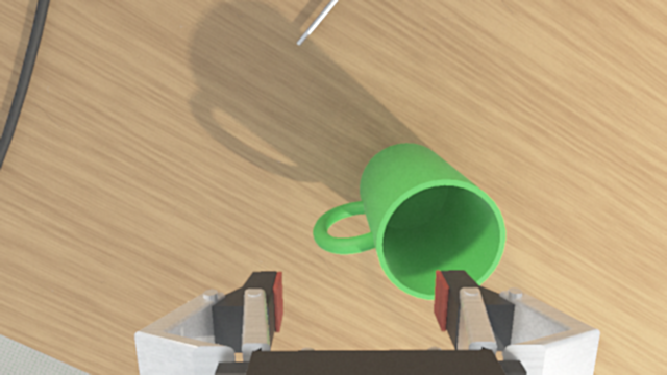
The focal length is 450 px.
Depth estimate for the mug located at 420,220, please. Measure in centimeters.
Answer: Approx. 35.2 cm.
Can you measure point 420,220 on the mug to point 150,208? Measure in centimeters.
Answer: Approx. 20.9 cm.
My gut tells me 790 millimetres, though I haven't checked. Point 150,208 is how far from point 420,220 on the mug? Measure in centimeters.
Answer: Approx. 20.9 cm.
